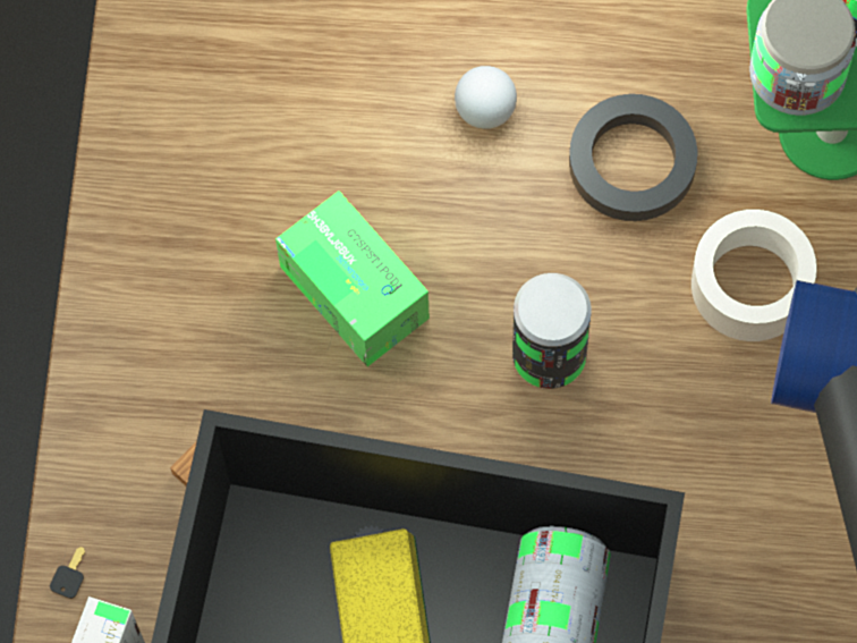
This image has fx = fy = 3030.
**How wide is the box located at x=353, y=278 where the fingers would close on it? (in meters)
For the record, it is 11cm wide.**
0.11 m

